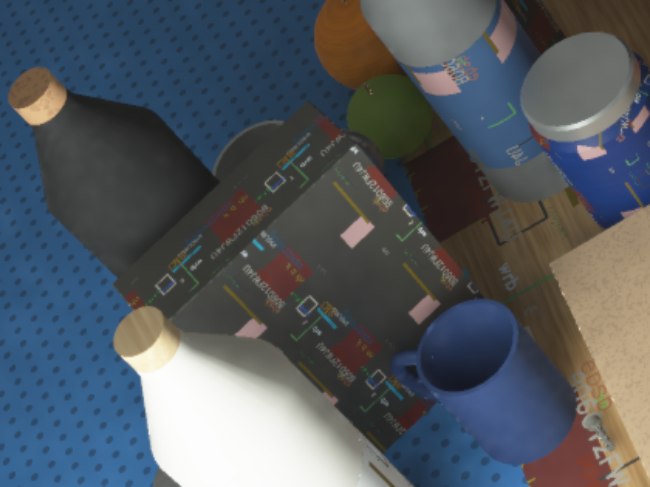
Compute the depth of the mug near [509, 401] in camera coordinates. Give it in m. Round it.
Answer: Somewhere near 1.26 m.
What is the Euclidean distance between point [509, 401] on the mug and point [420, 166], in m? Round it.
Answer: About 0.28 m.
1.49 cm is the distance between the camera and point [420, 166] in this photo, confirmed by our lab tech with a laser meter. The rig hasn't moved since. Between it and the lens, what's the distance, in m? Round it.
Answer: 1.49 cm can't be right. It looks like about 1.49 m.
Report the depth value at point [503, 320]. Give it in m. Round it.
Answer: It's about 1.29 m away.
